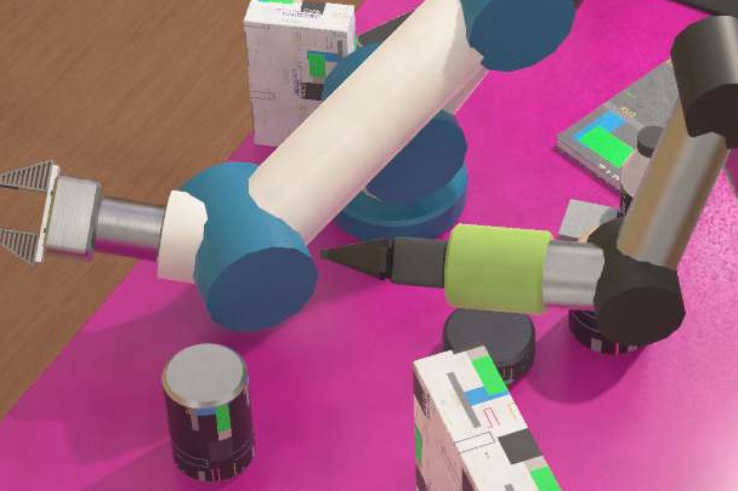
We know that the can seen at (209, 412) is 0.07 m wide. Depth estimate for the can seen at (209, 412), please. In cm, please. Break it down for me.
Actual size ≈ 7.0 cm, as given
Edge pixels: (167, 418), (250, 406)
Size in the image = sqrt((250 - 167)^2 + (418 - 406)^2) = 84 px
Focal length ≈ 2540 px
Distance from the camera = focal length * actual size / size in the image = 2540 * 7.0 / 84 = 211.7 cm
